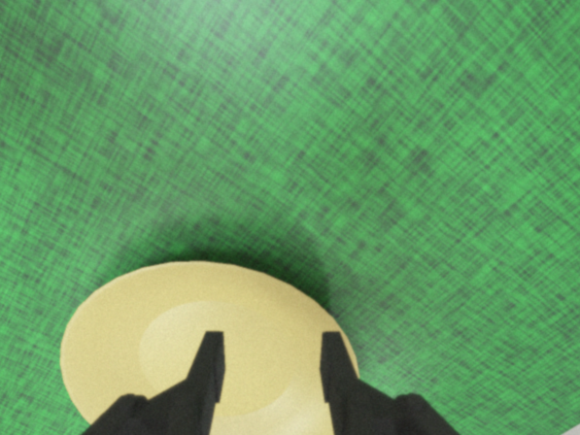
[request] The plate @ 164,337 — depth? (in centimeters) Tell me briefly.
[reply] 23.4 cm or so.
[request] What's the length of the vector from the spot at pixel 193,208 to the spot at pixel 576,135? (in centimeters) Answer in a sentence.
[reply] I'd say 20.9 cm.
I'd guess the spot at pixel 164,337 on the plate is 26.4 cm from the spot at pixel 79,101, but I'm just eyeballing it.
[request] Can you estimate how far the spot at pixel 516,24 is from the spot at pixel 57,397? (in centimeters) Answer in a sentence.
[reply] The distance is about 38.1 cm.
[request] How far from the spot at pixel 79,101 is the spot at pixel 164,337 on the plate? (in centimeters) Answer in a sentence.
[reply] I get 15.5 cm.
